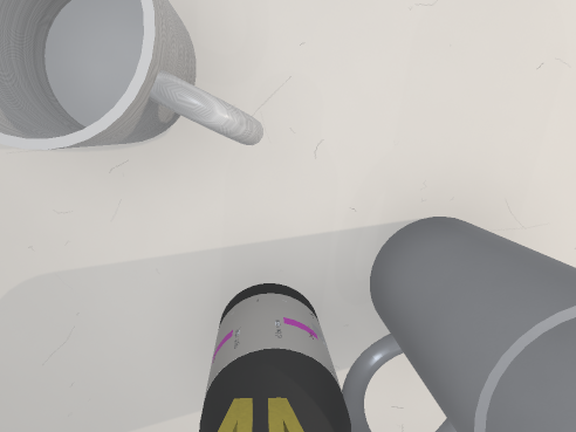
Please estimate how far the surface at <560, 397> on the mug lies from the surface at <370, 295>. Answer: about 8.9 centimeters
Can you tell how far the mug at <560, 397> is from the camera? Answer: about 16.8 centimeters
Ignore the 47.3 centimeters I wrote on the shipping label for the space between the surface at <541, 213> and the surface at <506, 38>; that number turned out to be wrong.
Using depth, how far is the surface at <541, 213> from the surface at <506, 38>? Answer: about 8.5 centimeters
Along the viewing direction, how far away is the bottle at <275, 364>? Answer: about 14.5 centimeters
